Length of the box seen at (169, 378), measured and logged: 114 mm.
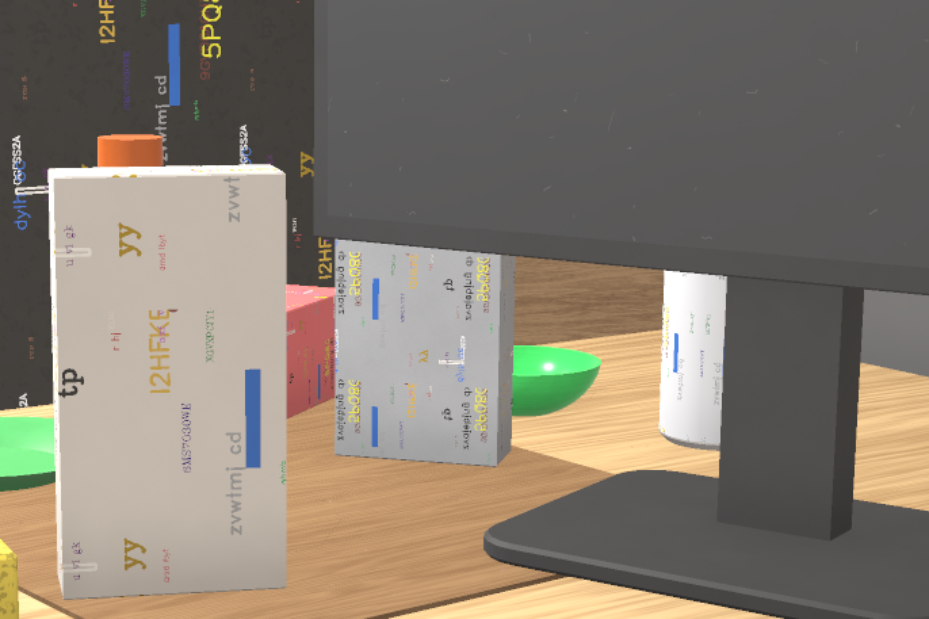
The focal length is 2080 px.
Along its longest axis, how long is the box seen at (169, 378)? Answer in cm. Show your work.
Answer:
True span: about 11.4 cm (given)
There's nothing to calculate: the length is 11.4 cm.
